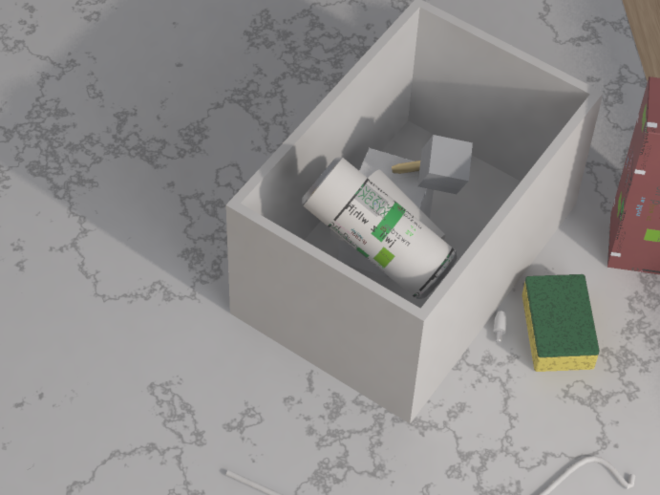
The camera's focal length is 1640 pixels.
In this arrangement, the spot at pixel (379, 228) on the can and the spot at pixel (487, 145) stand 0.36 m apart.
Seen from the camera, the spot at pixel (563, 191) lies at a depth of 1.92 m.
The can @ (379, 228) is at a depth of 1.71 m.
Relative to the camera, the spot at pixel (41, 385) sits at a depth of 1.85 m.
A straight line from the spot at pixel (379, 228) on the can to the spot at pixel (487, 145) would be 0.36 m long.
